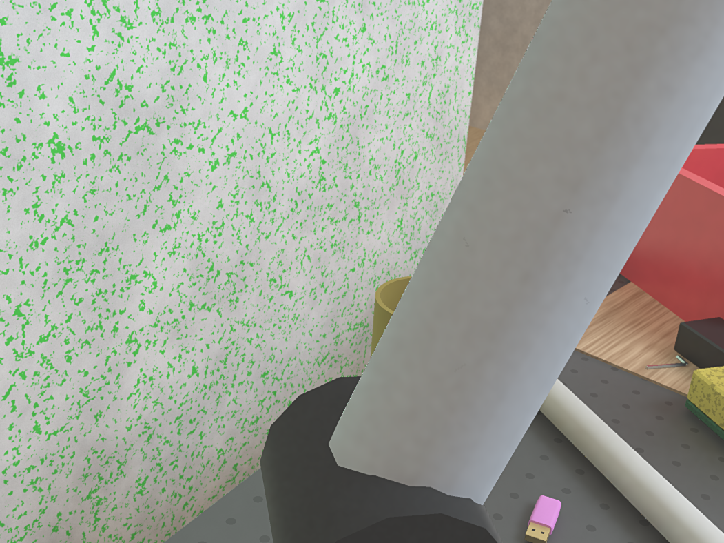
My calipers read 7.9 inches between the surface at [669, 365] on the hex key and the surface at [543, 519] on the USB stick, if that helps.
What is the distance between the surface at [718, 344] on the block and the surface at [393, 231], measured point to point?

Approximately 14.3 inches.

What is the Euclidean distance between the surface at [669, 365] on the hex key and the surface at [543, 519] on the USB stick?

7.9 inches.

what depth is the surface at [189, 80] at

Approximately 22 inches.

